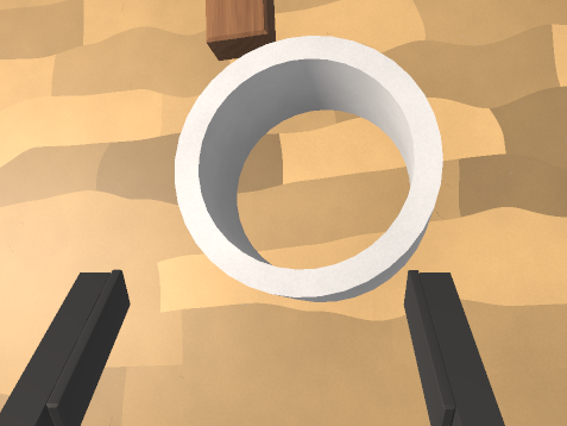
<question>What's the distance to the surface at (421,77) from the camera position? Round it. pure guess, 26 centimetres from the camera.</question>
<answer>23 centimetres</answer>
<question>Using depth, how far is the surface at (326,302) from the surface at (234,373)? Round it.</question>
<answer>5 centimetres</answer>
